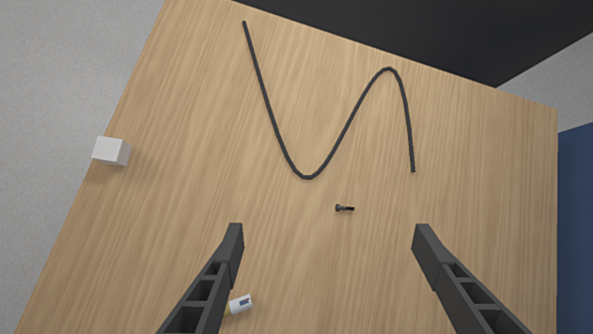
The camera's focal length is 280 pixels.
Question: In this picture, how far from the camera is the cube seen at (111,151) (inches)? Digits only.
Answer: 12

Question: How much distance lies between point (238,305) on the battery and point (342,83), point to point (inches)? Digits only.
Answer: 12.4

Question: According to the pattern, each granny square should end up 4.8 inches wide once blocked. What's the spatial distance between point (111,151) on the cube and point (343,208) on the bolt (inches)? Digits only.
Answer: 10.8

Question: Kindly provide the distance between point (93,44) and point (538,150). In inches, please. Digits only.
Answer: 58.4

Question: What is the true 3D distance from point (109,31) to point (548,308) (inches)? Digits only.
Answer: 61.9

